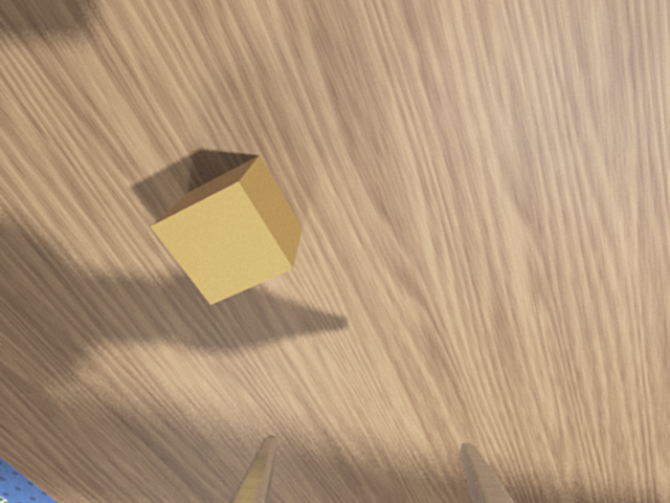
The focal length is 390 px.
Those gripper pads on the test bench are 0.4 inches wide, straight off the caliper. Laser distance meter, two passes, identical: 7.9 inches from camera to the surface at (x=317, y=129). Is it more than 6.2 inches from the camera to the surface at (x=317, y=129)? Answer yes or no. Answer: yes
